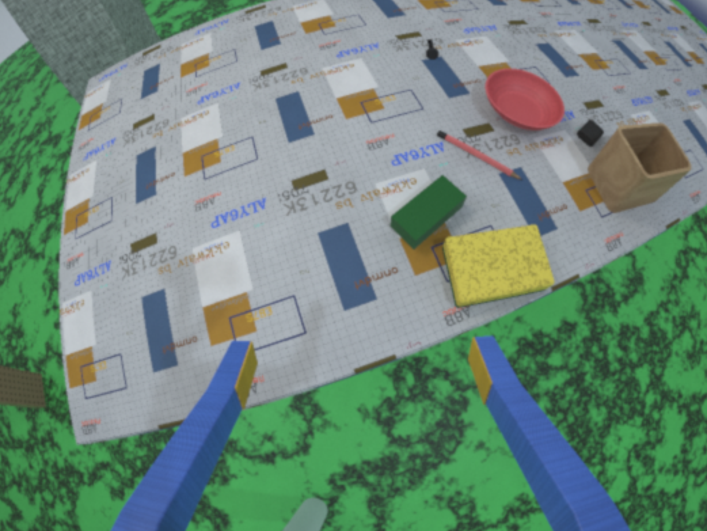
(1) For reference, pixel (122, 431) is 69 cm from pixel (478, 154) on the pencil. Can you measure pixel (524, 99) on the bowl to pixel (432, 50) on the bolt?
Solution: ~20 cm
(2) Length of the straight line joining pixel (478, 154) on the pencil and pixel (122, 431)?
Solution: 69 cm
